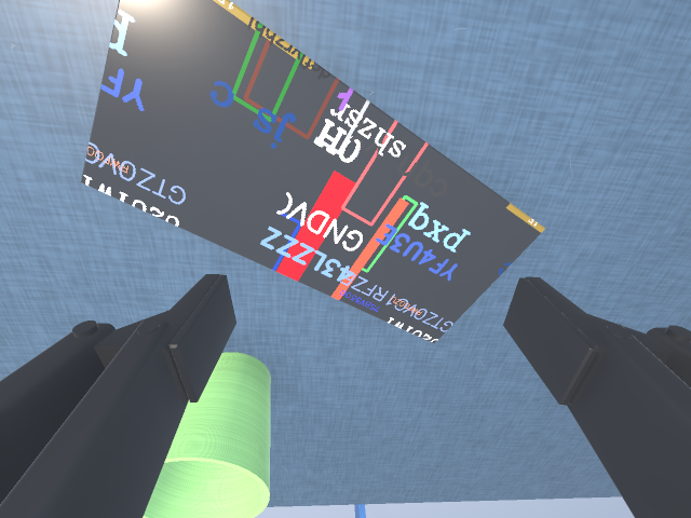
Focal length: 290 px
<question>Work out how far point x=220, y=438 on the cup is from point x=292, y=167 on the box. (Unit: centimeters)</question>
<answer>15.7 centimeters</answer>
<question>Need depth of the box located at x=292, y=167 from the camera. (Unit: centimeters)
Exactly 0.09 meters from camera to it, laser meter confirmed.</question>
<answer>9 centimeters</answer>
